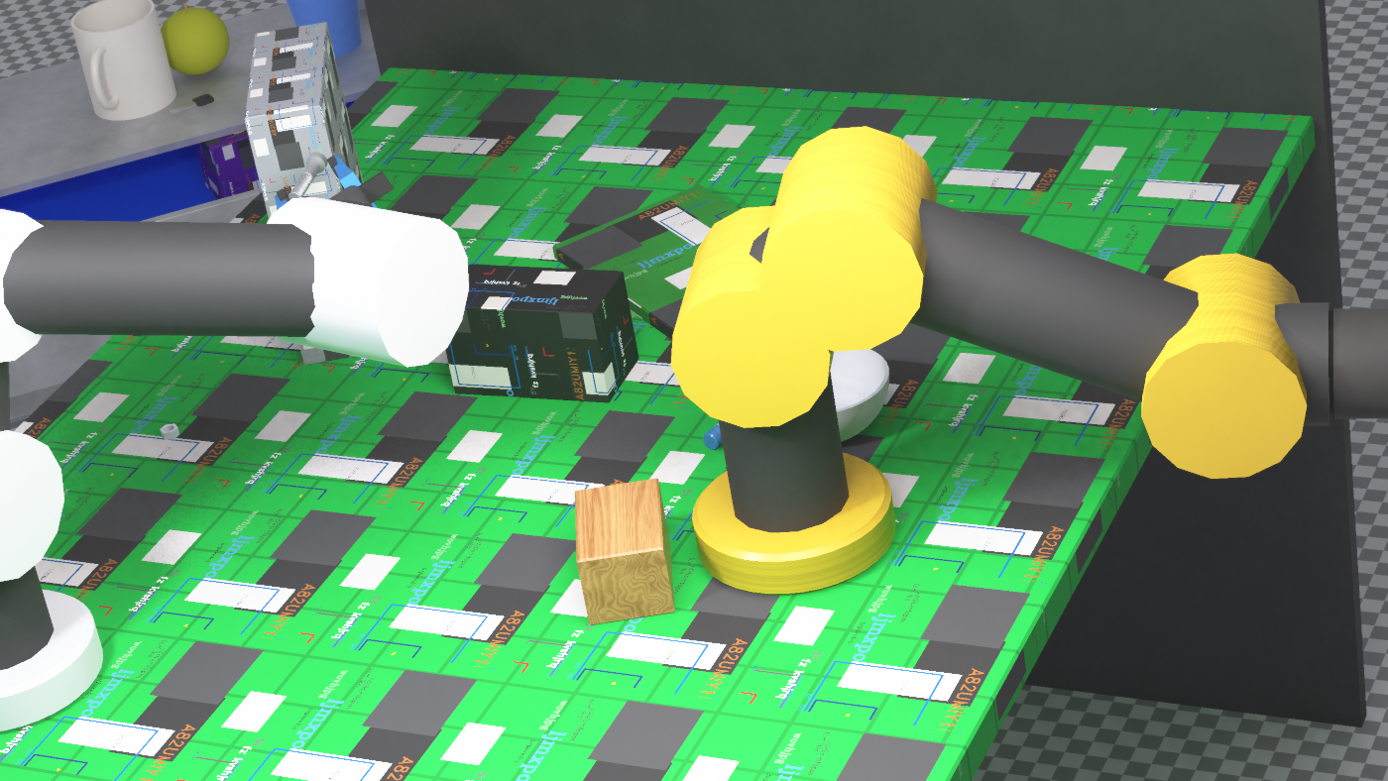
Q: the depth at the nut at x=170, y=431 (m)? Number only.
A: 2.62
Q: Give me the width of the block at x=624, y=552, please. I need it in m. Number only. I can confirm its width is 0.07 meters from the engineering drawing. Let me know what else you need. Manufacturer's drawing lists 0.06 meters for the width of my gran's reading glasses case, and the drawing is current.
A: 0.07
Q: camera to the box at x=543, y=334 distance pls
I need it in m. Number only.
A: 2.79
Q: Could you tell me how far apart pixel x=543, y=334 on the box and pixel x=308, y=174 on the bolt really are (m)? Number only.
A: 0.24
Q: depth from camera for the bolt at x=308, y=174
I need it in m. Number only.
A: 2.78
